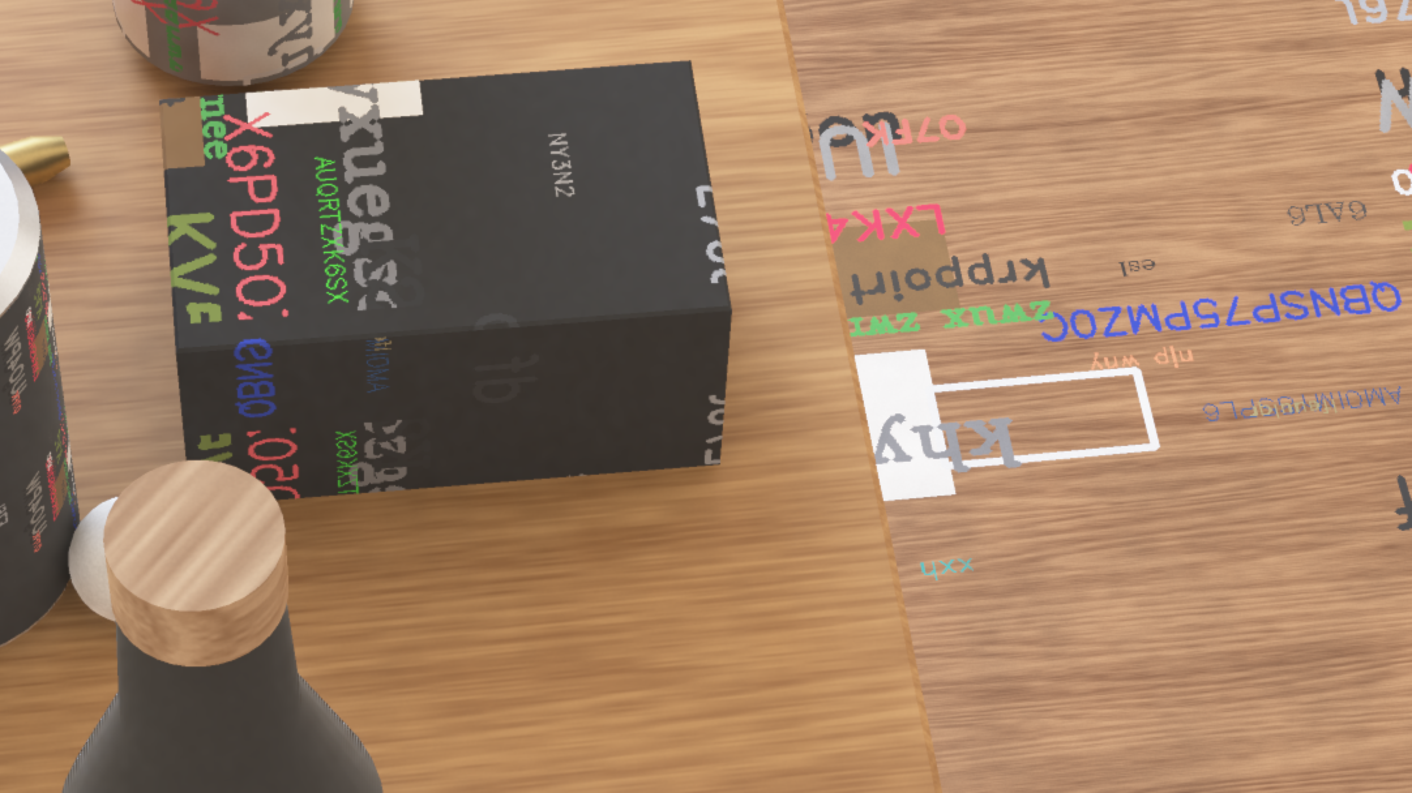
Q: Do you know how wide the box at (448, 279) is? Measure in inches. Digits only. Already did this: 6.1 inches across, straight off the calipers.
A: 6.1
